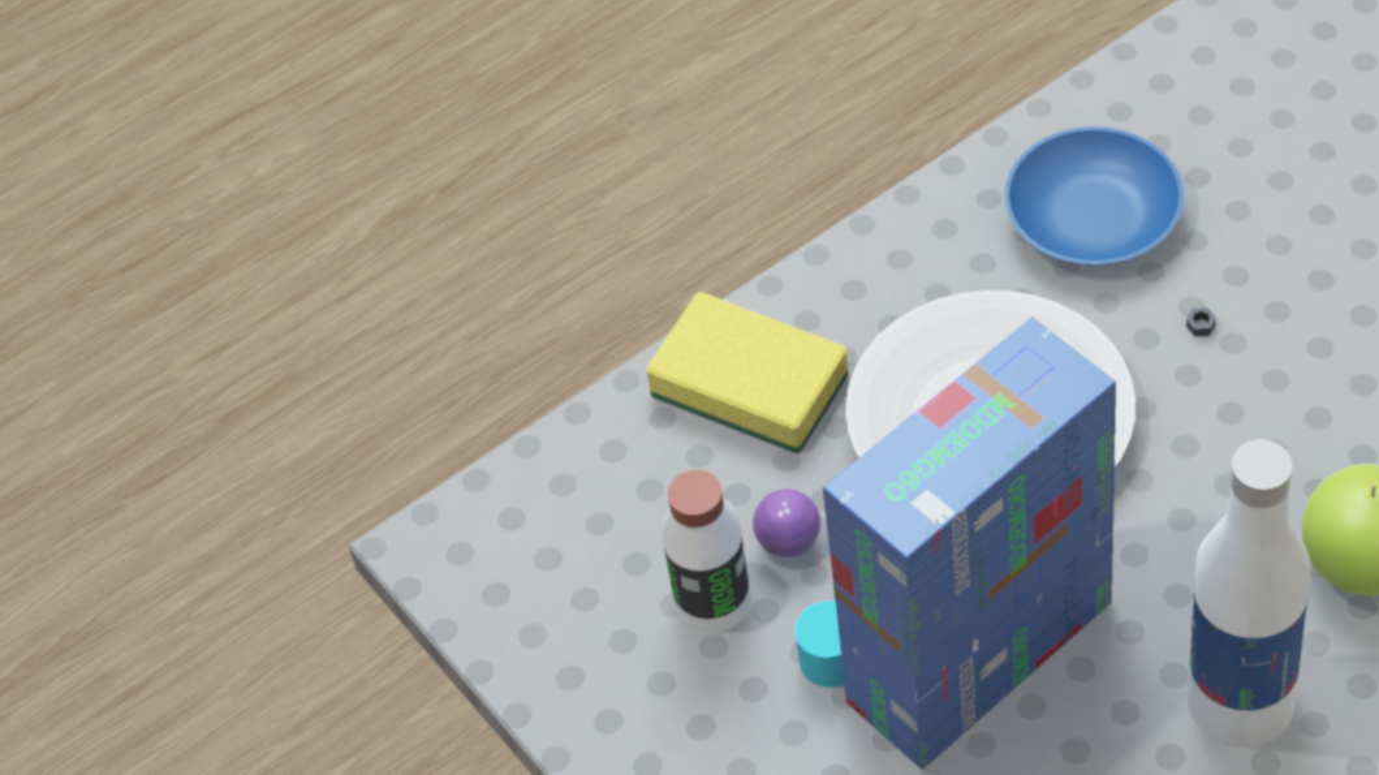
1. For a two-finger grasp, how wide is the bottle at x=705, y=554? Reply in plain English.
Looks like 4 cm.
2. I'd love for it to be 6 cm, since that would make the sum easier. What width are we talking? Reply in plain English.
I'd estimate 4 cm.
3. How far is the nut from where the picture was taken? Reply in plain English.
Roughly 188 cm from the viewpoint.
